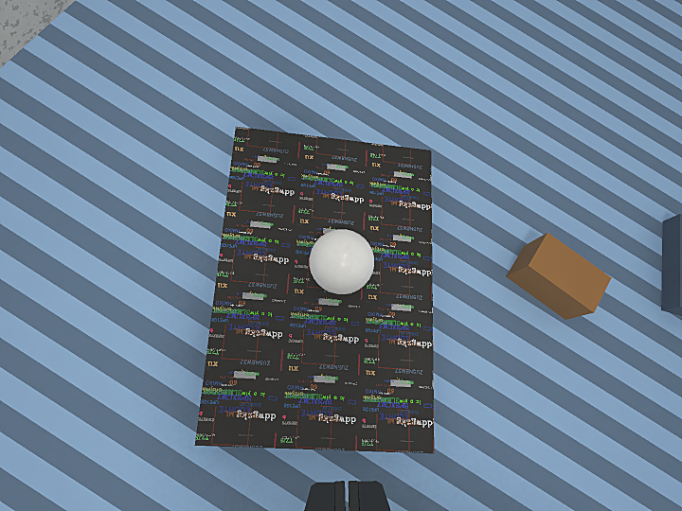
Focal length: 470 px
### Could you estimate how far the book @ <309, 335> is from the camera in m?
0.314 meters.

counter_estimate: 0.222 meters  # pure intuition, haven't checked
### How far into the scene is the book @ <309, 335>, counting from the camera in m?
0.314 meters.

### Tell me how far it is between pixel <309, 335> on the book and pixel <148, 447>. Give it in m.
0.122 meters.

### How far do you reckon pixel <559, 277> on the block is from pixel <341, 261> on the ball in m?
0.163 meters.

